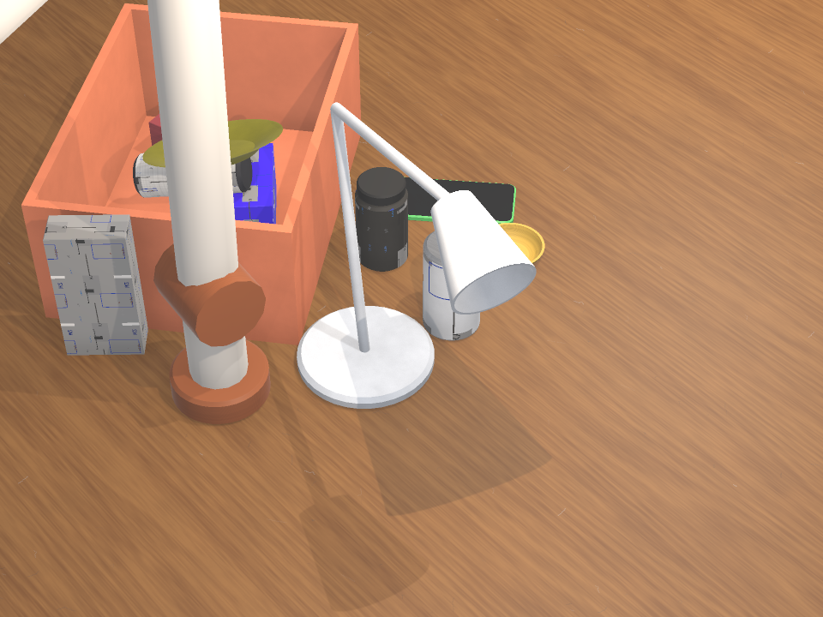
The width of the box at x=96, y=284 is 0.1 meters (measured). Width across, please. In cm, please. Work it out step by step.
True size: about 10.0 cm (given)
Answer: 10.0 cm
